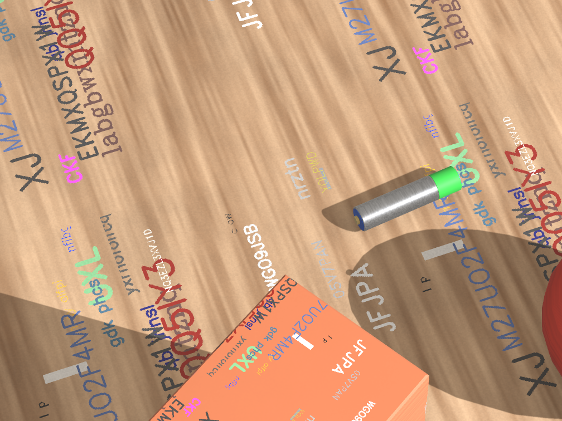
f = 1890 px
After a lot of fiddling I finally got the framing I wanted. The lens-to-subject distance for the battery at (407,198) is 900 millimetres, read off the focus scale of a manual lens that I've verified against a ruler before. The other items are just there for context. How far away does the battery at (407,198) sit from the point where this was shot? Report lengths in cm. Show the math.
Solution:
Depth = 90.0 cm (as stated)
There's nothing to calculate: the depth is 90.0 cm.
